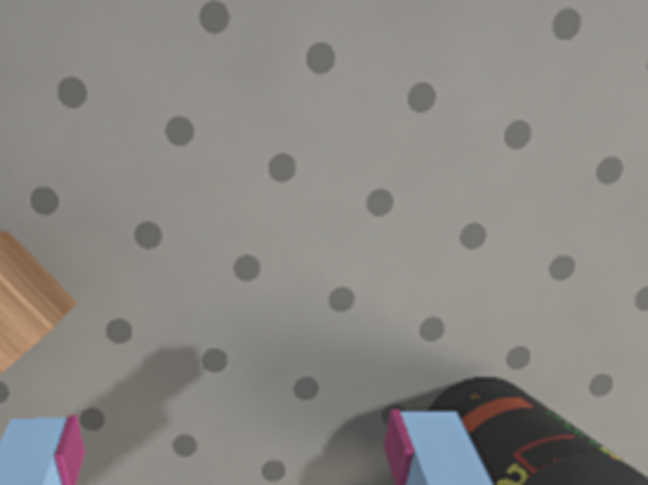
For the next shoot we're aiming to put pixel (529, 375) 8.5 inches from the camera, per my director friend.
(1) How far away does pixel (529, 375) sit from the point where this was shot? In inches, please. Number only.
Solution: 10.5
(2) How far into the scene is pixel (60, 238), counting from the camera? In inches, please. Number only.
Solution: 8.5
